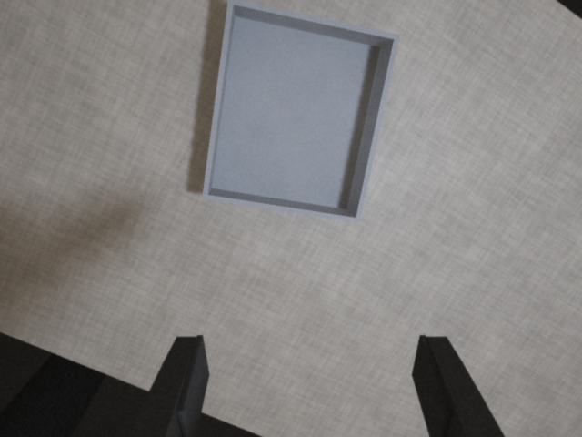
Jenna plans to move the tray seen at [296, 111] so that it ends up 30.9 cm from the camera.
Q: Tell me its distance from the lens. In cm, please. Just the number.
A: 36
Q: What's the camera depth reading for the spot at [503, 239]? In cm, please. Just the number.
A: 41
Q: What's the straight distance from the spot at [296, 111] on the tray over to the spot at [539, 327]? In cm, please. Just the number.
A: 34.1
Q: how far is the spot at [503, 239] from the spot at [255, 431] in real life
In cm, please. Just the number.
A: 32
